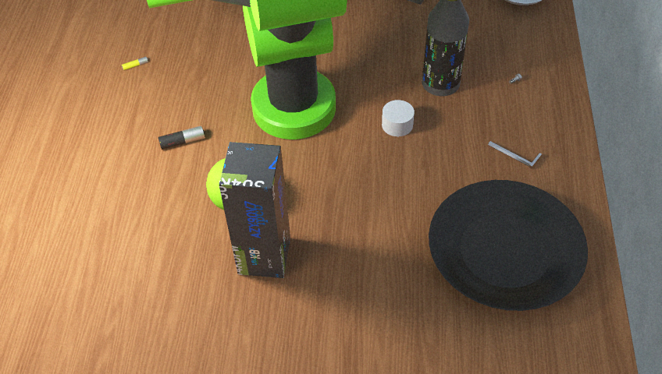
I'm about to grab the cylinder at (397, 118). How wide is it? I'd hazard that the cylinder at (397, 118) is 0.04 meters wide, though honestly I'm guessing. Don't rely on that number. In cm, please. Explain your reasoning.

Distance from the camera ≈ 126.9 cm
Edge pixels: (383, 117), (413, 119)
Span in the image = sqrt((413 - 383)^2 + (119 - 117)^2) = 30 px
Focal length ≈ 810 px
Physical span = distance from the camera * span in the image / focal length = 126.9 * 30 / 810 = 4.7 cm
